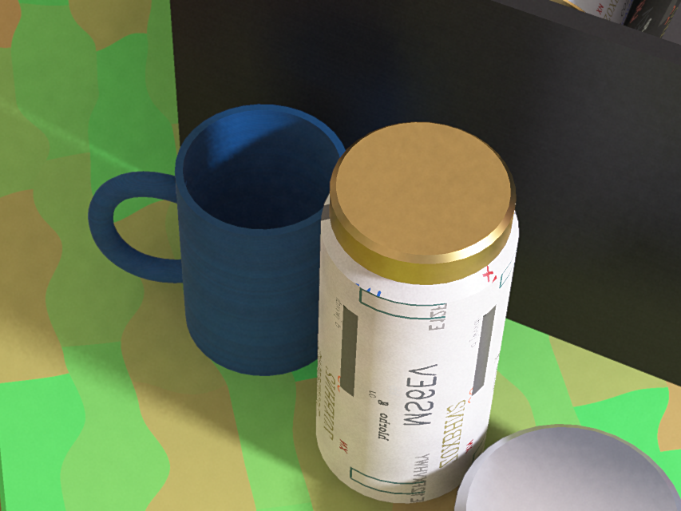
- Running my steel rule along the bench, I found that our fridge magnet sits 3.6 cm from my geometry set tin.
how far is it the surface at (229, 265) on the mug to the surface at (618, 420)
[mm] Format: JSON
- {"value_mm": 170}
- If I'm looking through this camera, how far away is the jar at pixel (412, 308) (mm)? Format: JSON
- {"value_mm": 578}
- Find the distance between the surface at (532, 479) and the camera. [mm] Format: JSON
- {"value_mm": 649}
